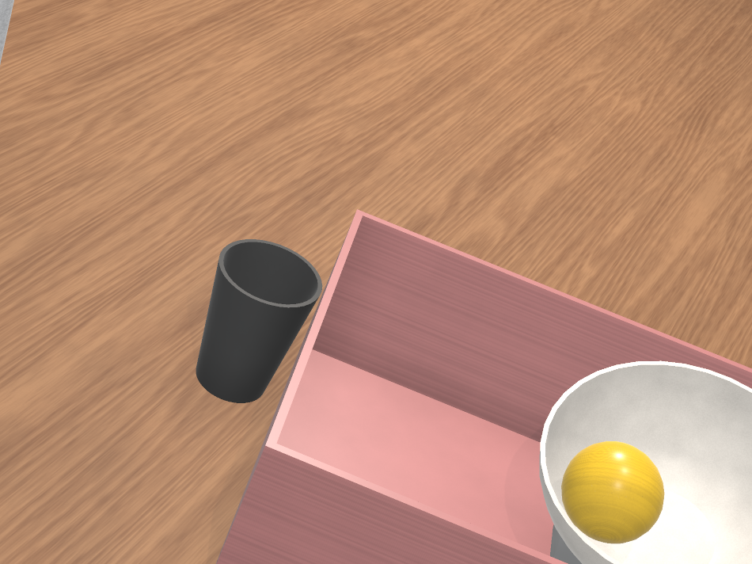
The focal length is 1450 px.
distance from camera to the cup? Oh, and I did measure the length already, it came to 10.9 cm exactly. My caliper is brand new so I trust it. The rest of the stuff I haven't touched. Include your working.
True span = 10.9 cm, as given
Edges: (204, 388), (285, 247)
Apparent span = sqrt((285 - 204)^2 + (388 - 247)^2) = 163 px
Distance from the camera = focal length * true span / apparent span = 1450 * 10.9 / 163 = 97.0 cm
